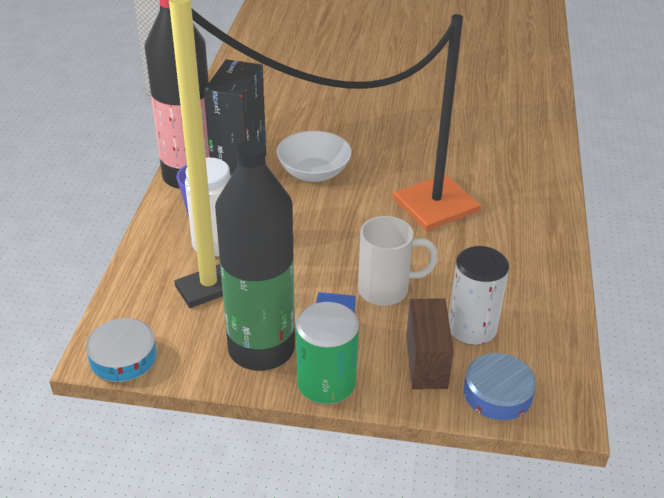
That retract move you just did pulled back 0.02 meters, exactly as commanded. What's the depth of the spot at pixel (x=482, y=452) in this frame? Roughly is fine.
1.96 meters
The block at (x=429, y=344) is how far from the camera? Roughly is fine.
1.09 meters
